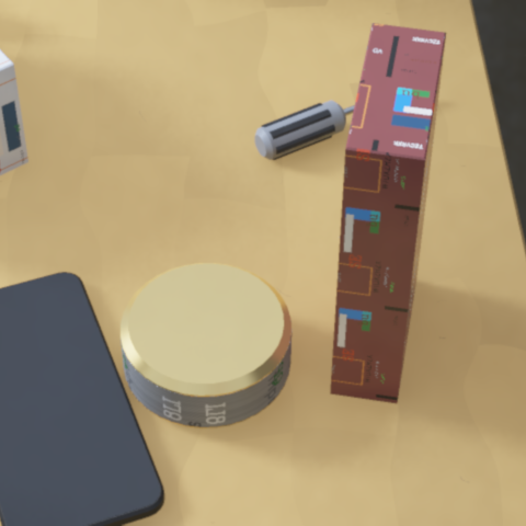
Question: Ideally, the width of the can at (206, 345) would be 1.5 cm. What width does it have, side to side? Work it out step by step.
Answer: Depth ≈ 76.9 cm
Edge pixels: (122, 345), (290, 345)
Apparent span = 290 - 122 = 168 px
Focal length ≈ 1570 px
True span = depth × apparent span / focal length = 76.9 × 168 / 1570 = 8.2 cm
